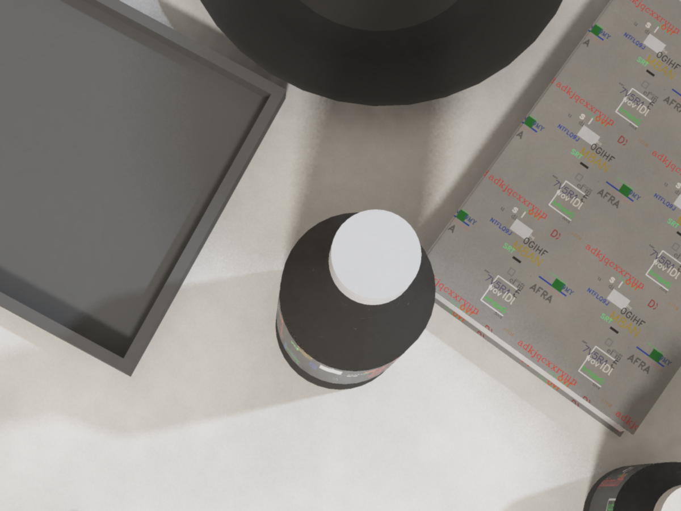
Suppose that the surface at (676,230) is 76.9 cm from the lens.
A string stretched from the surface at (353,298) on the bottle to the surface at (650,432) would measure 26.9 cm.
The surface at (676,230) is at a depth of 76.9 cm.
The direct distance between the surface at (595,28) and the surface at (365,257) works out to 27.4 cm.
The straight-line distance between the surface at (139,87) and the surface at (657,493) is 30.5 cm.
